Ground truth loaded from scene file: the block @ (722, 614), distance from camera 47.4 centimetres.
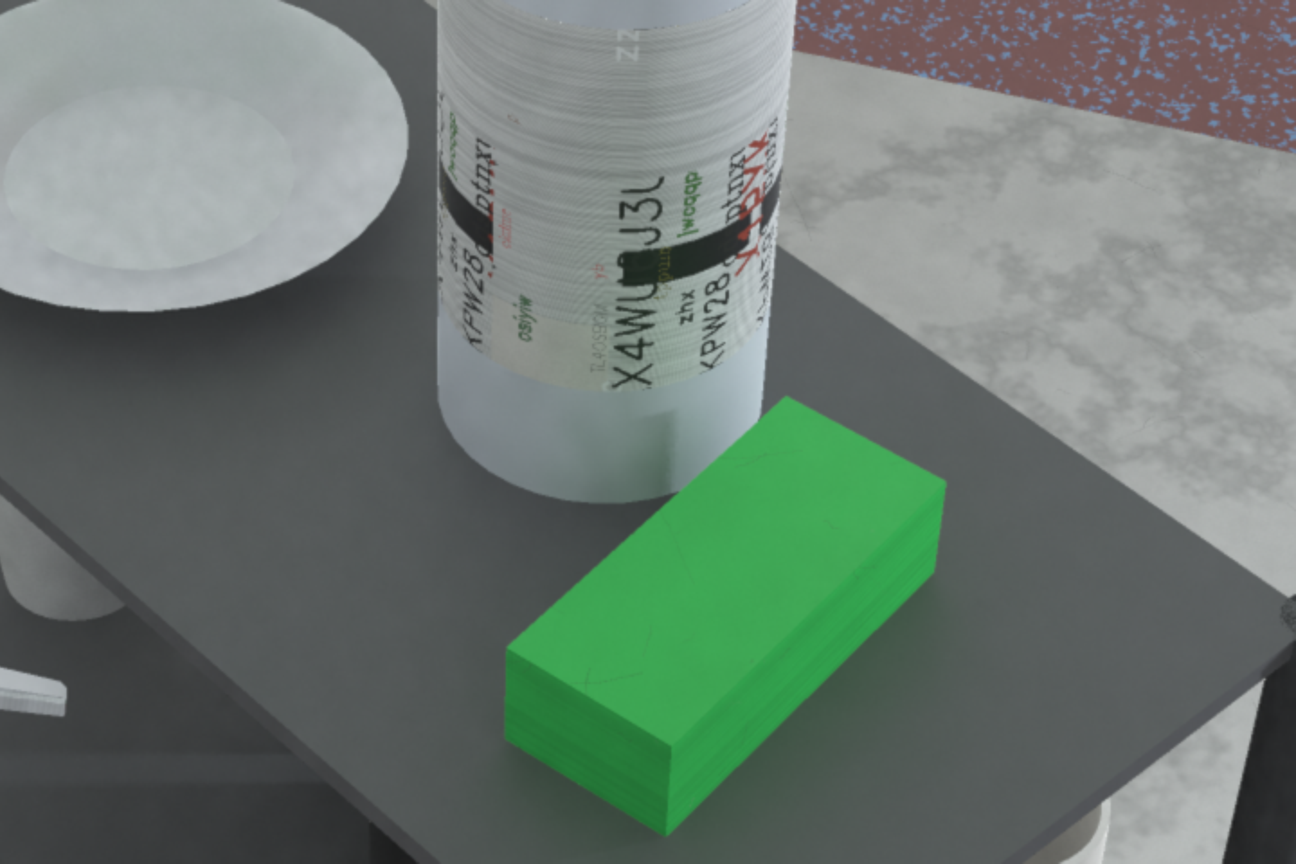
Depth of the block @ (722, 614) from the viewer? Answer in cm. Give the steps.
Depth ≈ 47.4 cm (given)
No estimate is needed, so the answer is 47.4 cm.
